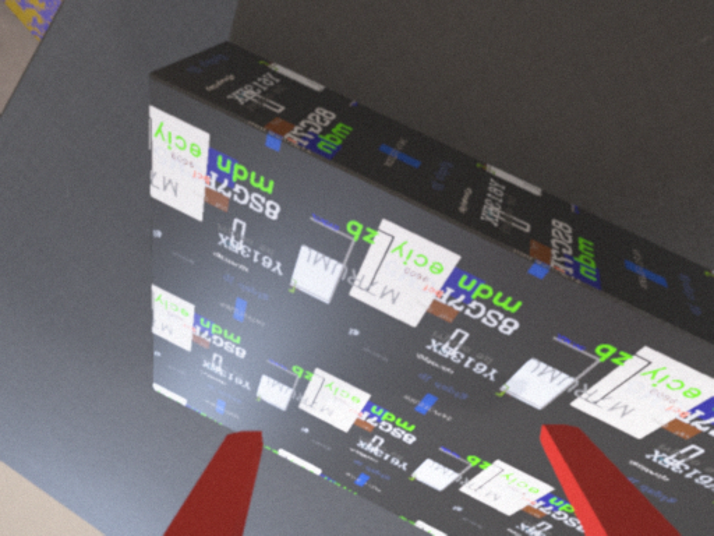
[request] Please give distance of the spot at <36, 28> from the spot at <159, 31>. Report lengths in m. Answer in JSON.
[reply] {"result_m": 1.469}
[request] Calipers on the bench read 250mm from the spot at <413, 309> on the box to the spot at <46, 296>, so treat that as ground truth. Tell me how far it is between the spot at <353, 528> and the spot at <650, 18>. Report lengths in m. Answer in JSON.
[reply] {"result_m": 0.339}
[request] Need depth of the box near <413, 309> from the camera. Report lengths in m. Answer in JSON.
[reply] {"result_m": 0.128}
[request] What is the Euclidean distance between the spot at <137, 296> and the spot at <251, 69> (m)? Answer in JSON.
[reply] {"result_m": 0.158}
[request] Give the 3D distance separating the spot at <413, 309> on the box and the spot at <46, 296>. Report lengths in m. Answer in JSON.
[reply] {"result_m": 0.25}
